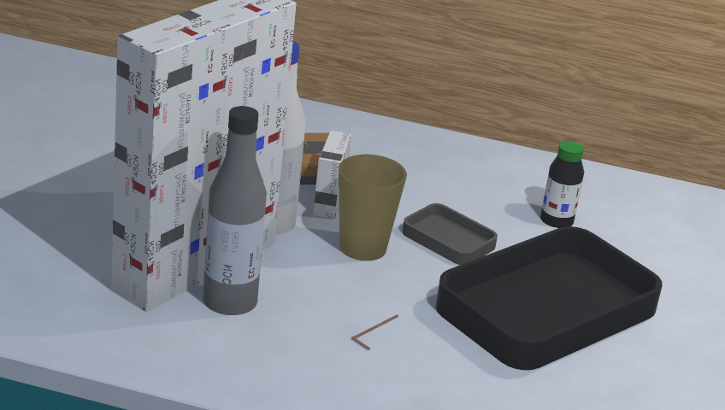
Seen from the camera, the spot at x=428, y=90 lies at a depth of 2.3 metres.
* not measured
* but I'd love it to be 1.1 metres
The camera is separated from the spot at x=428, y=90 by 2.3 metres.
